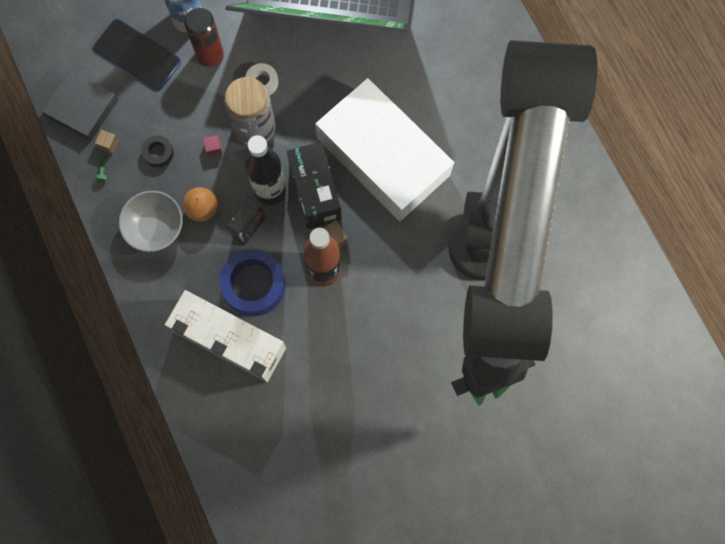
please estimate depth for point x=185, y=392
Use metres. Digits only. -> 1.564
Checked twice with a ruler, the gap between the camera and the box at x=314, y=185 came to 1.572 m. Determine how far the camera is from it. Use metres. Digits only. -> 1.572
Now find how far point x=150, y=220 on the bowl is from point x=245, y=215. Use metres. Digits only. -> 0.199
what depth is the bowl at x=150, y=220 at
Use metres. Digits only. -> 1.63
